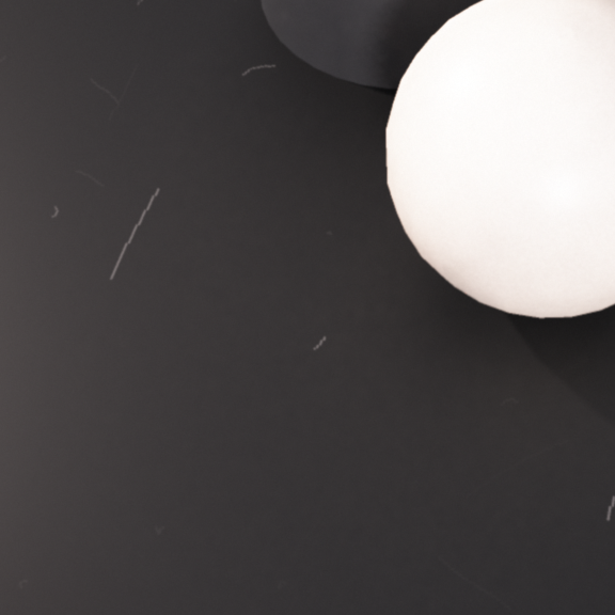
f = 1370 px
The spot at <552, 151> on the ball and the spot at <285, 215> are 0.086 meters apart.
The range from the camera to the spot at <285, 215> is 0.313 meters.
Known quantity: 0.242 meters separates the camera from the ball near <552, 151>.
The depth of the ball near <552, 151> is 0.242 meters.
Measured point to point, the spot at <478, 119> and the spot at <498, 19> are 0.022 meters apart.
